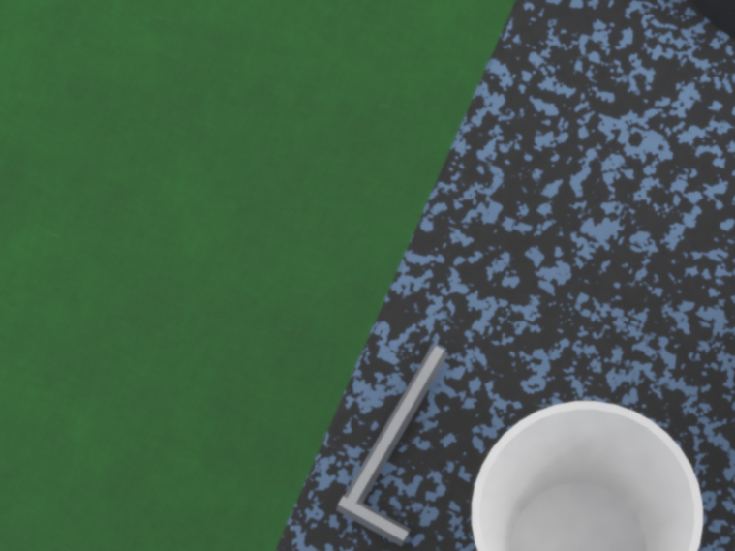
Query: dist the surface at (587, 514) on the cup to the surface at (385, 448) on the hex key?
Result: 8.4 centimetres.
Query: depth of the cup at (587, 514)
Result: 102.3 centimetres.
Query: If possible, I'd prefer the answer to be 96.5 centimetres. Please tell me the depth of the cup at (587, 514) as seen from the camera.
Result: 102.3 centimetres.
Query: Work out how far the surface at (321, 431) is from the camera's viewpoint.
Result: 169.4 centimetres.
